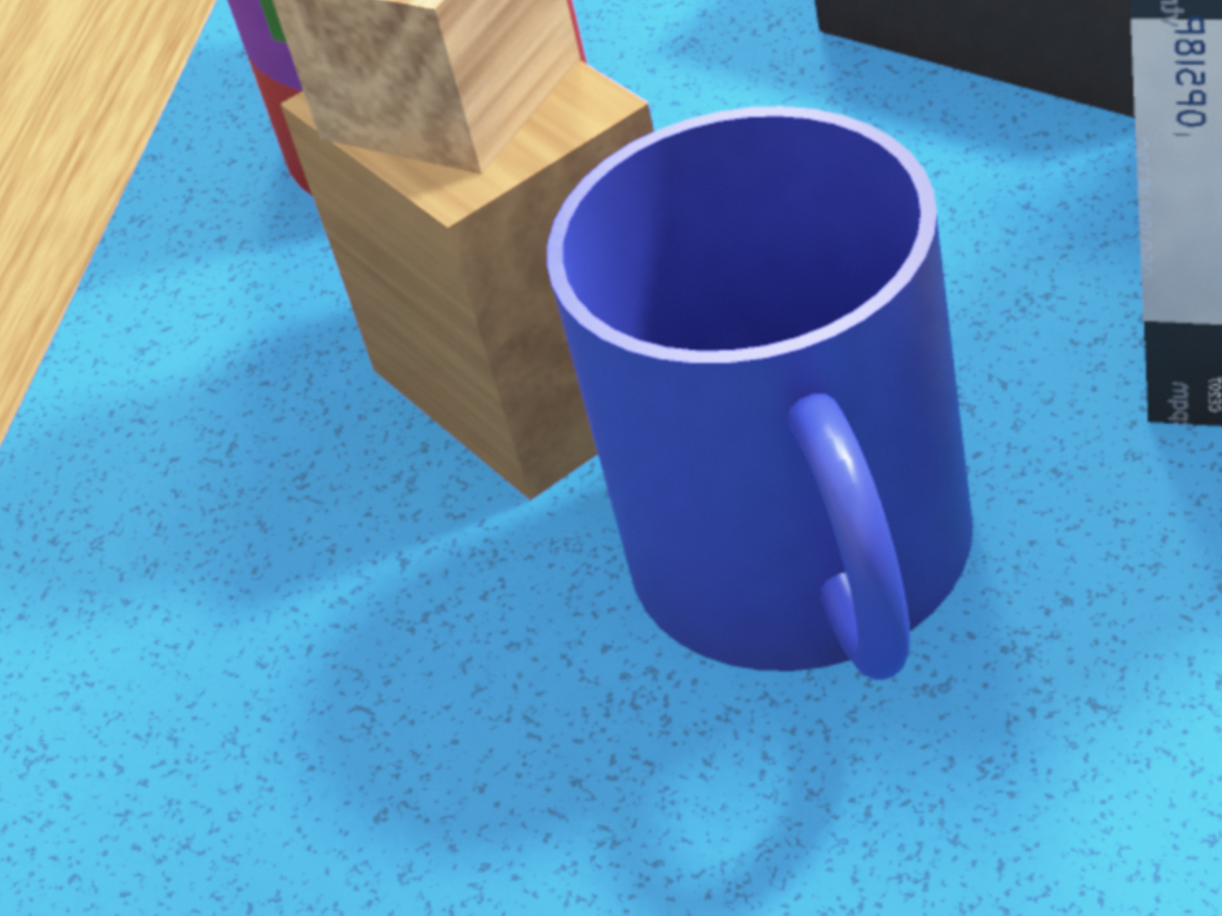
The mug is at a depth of 44.7 cm.
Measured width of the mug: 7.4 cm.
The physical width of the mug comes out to 7.4 cm.
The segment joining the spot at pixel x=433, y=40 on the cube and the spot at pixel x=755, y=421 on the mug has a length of 10.6 cm.
